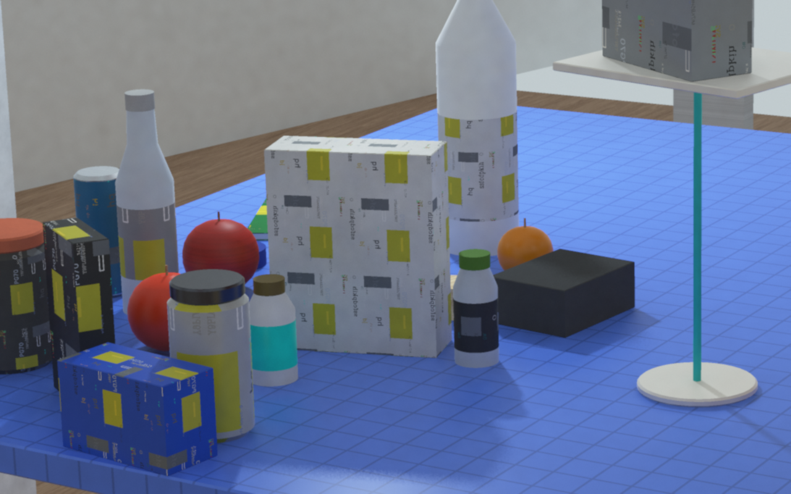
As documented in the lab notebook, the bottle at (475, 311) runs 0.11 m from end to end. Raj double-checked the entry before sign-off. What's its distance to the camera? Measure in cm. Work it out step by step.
Real size ≈ 11.0 cm (given)
Endpoints: (474, 249), (477, 367)
Size in the image = √((477 − 474)² + (367 − 249)²) = 118 px
Focal length ≈ 2520 px
Depth = focal length × real size ÷ size in the image = 2520 × 11.0 ÷ 118 = 234.9 cm
